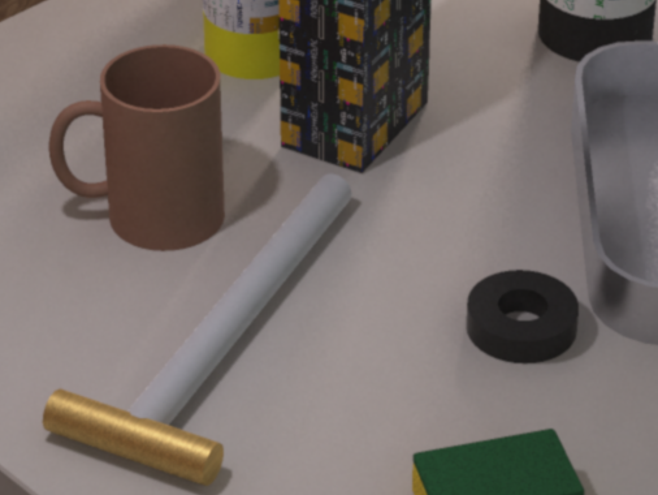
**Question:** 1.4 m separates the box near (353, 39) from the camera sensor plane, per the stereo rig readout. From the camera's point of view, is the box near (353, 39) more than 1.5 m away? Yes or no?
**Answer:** no

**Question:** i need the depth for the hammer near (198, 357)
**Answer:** 1.29 m

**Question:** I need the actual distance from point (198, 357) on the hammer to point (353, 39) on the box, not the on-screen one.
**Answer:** 0.23 m

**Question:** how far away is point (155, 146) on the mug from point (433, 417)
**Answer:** 0.23 m

